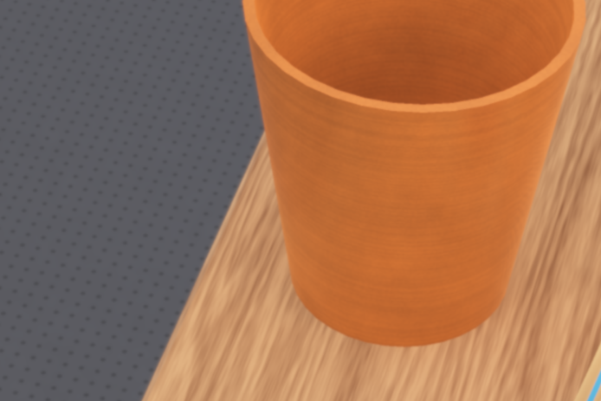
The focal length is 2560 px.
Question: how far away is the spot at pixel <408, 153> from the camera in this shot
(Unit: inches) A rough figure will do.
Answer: Looks like 25 inches.

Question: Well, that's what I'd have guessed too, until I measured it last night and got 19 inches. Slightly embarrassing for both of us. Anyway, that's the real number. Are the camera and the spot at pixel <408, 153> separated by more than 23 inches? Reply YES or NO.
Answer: NO

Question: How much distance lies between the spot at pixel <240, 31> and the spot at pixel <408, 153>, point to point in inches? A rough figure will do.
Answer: Straight line: 49 inches.

